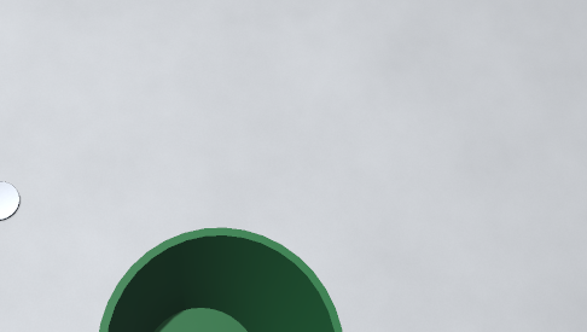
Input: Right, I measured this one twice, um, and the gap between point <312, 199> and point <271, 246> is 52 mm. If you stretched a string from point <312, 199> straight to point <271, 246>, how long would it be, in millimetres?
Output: 52 mm
